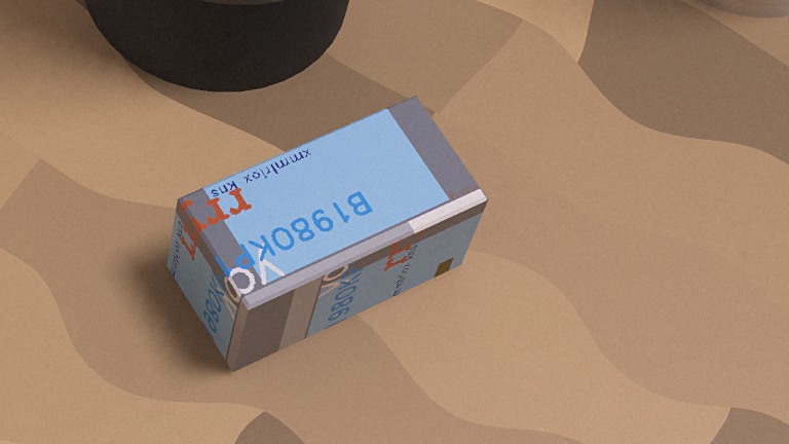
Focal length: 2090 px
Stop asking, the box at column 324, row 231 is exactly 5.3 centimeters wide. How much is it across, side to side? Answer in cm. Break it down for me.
True size ≈ 5.3 cm (your figure)
Answer: 5.3 cm
